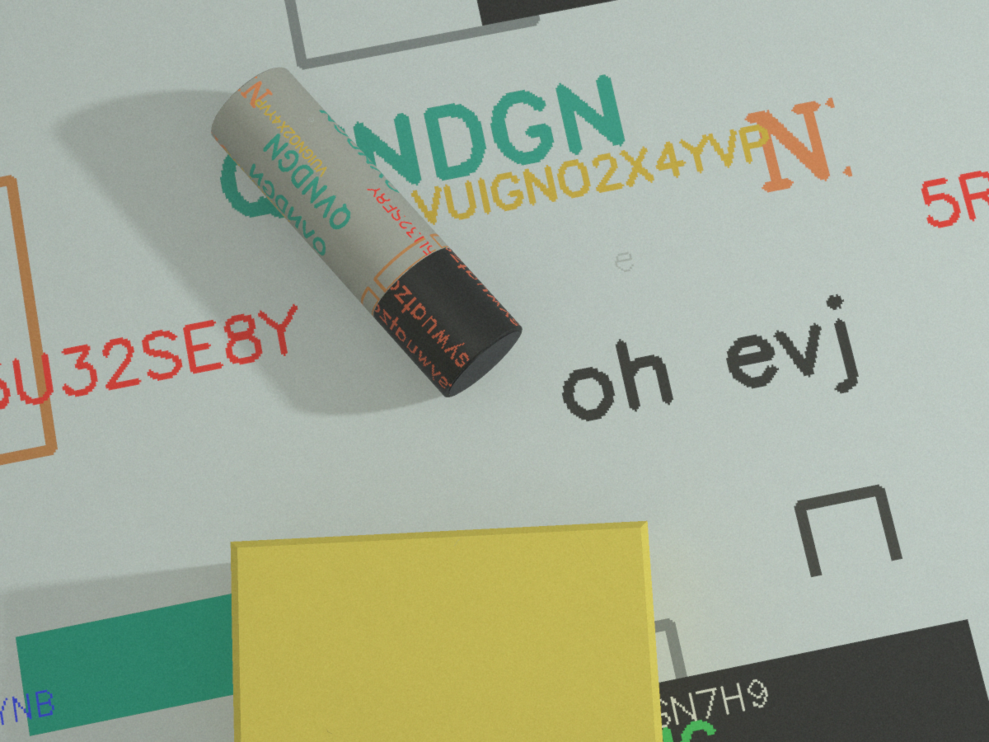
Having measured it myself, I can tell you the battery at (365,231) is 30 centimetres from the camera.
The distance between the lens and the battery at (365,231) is 30 centimetres.
